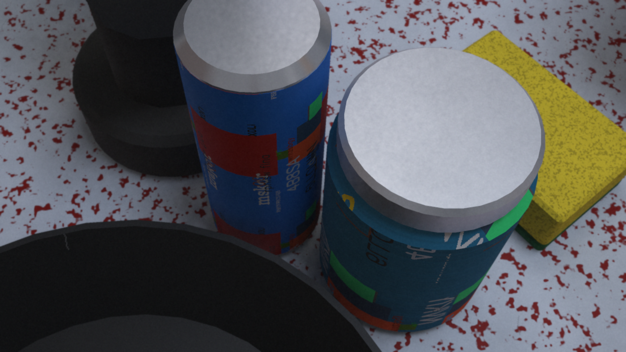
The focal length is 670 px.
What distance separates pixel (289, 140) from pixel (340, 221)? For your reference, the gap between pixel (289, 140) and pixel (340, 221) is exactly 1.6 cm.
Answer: 1.6 cm
